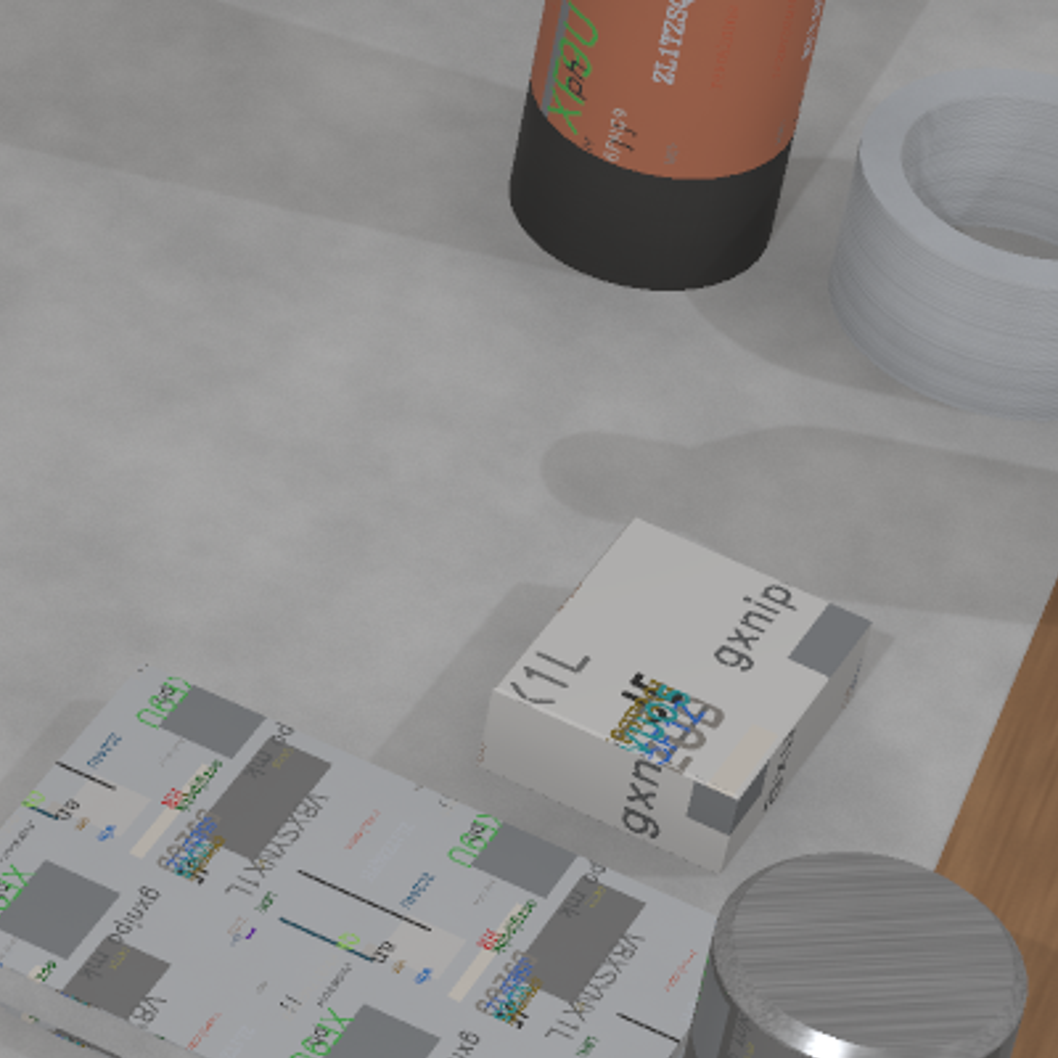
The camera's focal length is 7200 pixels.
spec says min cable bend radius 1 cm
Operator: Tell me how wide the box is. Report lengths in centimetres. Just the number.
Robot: 8
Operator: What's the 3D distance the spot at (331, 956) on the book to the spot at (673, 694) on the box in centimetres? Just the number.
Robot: 13
